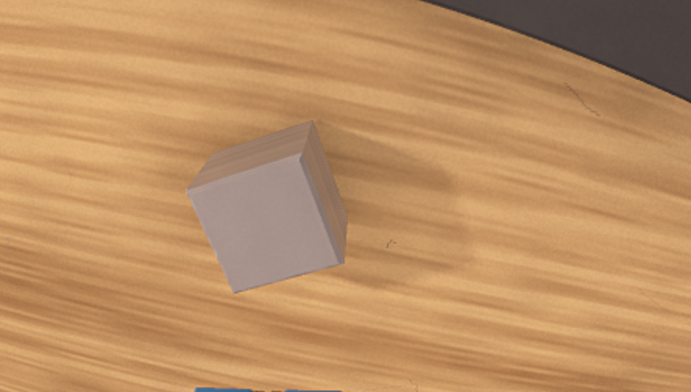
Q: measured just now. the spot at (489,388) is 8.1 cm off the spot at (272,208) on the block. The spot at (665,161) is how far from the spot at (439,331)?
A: 6.7 cm
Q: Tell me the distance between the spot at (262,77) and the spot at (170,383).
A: 8.6 cm
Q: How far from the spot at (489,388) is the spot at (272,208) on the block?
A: 8.1 cm
